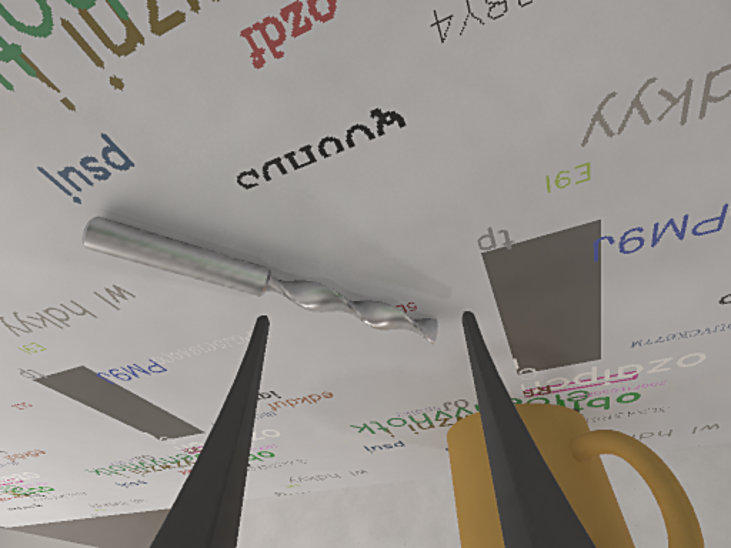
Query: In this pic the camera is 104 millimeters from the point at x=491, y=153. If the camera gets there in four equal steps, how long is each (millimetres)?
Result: 26 millimeters.
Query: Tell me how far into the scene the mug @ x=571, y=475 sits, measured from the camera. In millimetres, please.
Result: Roughly 186 millimeters.
